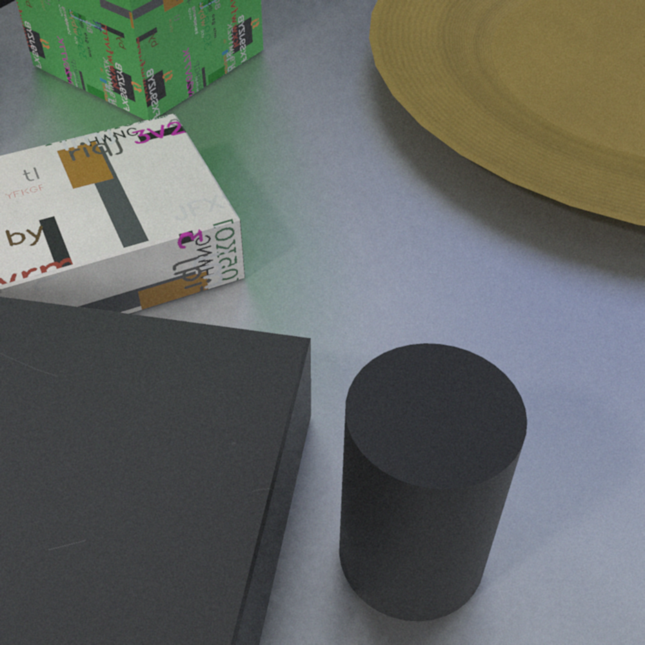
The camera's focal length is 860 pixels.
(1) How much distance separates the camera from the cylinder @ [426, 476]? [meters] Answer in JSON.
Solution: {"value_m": 0.168}
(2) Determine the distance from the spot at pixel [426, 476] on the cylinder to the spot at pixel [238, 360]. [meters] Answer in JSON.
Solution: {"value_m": 0.07}
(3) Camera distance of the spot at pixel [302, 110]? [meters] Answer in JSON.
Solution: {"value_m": 0.362}
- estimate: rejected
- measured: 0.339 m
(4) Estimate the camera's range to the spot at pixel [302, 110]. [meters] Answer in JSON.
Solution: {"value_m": 0.339}
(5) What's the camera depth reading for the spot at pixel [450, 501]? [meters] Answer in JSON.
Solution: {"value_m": 0.159}
